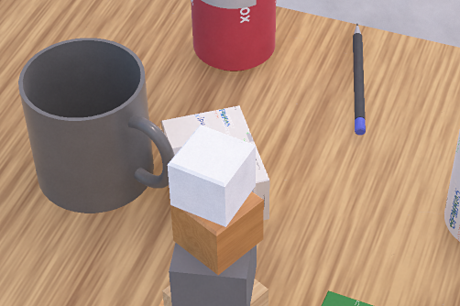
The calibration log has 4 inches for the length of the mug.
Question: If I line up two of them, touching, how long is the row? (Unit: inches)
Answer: 8 inches

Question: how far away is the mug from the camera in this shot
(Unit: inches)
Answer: 23.8 inches

